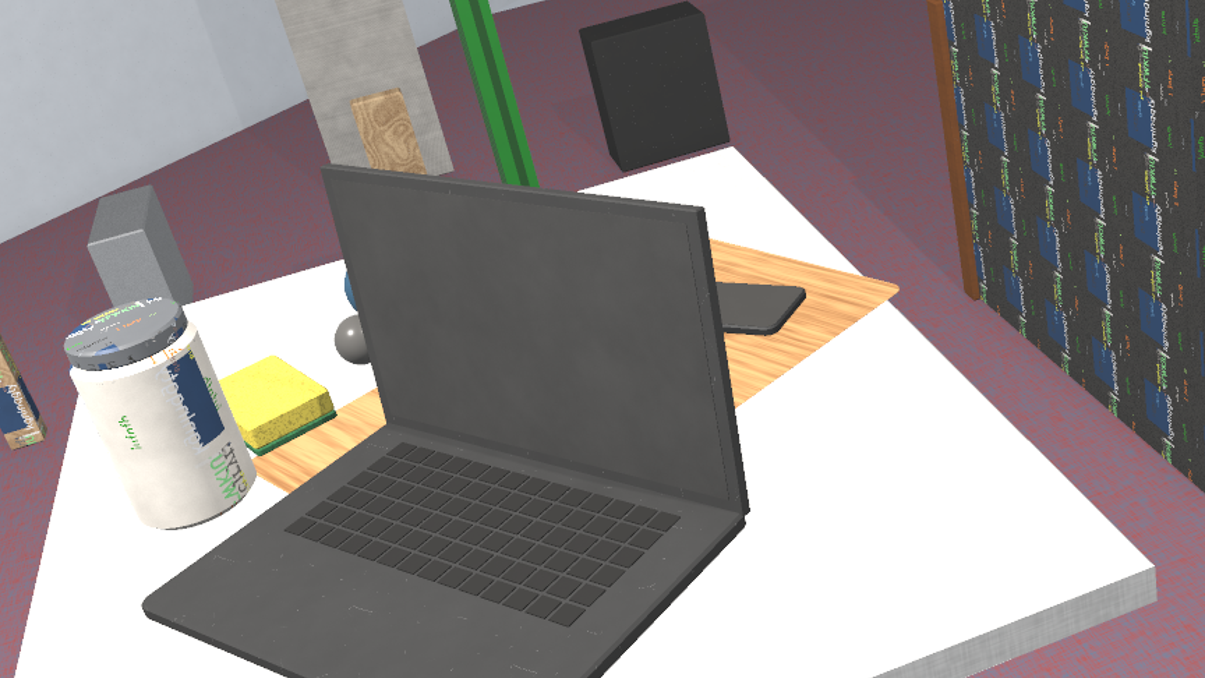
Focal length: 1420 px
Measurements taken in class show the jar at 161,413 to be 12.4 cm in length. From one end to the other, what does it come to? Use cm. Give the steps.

True size = 12.4 cm (from the question)
Answer: 12.4 cm
